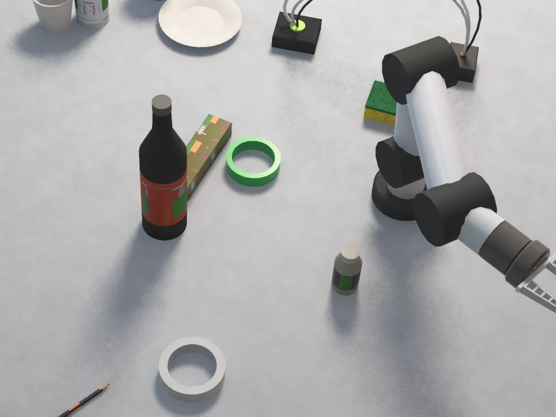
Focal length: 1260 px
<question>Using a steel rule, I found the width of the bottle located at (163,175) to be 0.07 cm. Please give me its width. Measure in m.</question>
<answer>It looks closer to 0.07m, so I'd double-check that 0.07 cm.</answer>
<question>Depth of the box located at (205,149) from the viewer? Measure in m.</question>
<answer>Approximately 2.2m</answer>
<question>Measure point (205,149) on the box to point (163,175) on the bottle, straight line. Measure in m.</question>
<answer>Approximately 0.23m</answer>
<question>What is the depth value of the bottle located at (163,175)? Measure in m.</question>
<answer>Approximately 1.99m</answer>
